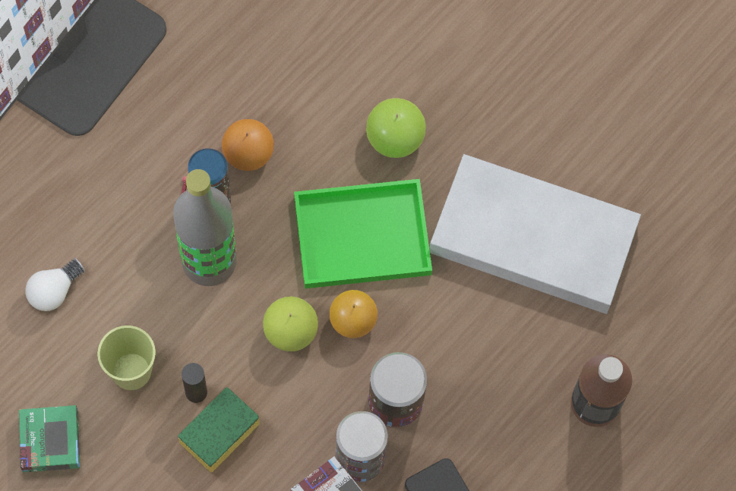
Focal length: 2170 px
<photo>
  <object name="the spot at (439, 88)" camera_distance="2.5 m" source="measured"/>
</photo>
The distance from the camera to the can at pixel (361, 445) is 2.25 m.
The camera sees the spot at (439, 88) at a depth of 2.5 m.
